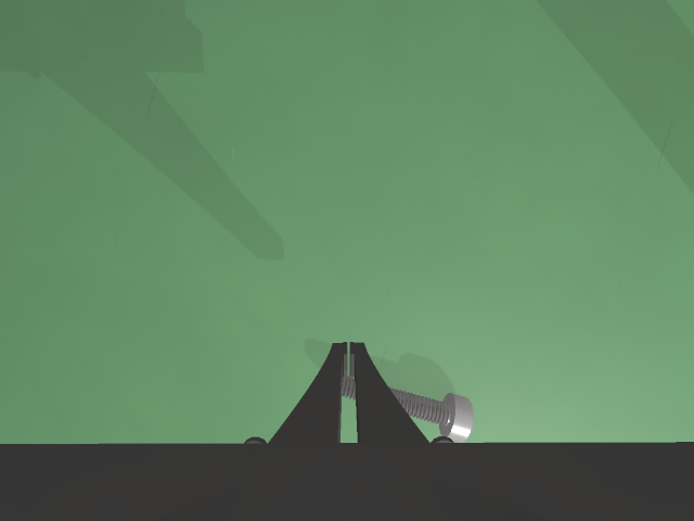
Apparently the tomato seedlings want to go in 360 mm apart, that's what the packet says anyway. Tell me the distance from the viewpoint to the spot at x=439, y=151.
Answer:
189 mm
